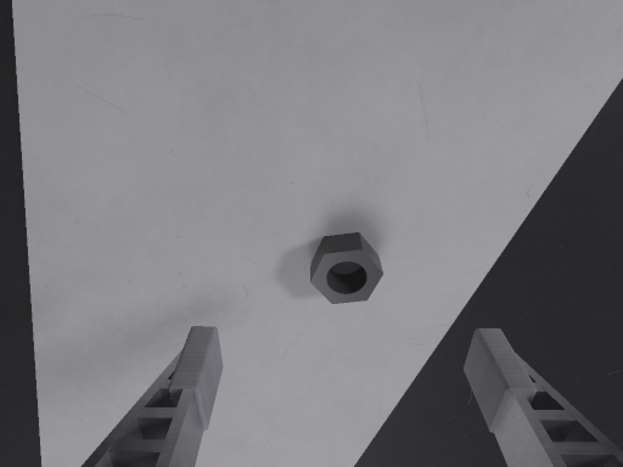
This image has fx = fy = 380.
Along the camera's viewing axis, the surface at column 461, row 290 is 0.216 m out.
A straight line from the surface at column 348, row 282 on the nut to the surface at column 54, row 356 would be 0.198 m long.
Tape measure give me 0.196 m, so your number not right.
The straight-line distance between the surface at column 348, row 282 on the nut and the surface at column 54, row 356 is 0.196 m.
